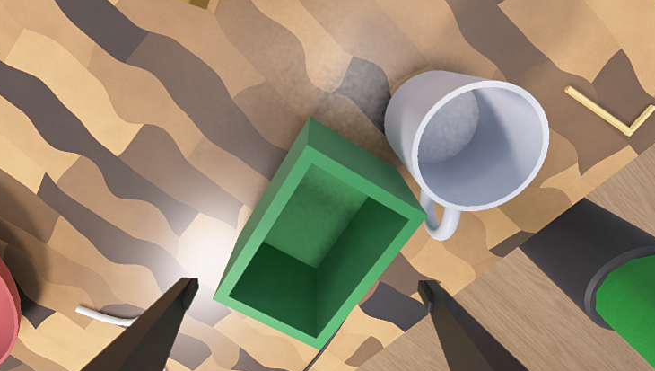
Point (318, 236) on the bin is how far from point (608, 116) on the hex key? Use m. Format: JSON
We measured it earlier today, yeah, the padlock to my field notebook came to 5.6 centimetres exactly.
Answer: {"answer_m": 0.241}
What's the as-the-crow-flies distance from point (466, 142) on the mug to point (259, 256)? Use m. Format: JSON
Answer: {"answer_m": 0.187}
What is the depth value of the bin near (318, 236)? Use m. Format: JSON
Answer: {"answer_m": 0.312}
